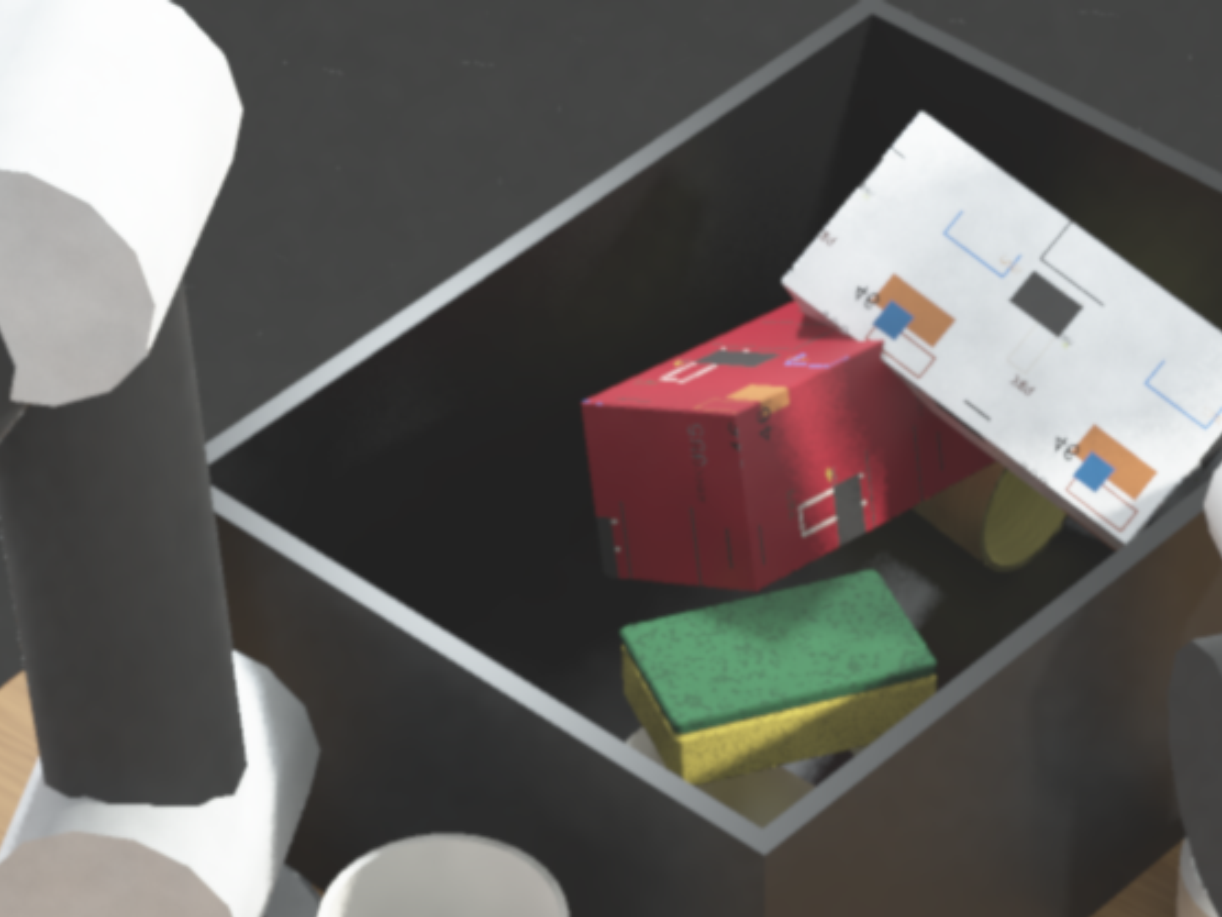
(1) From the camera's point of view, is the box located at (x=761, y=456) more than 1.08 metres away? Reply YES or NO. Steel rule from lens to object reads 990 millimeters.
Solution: NO.
